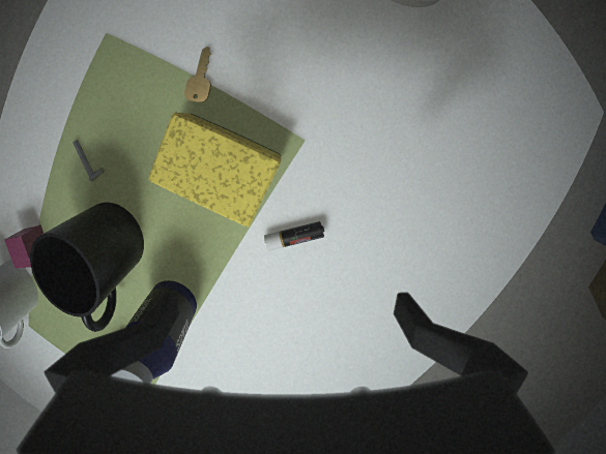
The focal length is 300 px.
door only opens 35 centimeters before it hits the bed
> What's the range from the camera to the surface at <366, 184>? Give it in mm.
253
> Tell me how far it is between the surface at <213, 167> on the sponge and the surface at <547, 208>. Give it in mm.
359
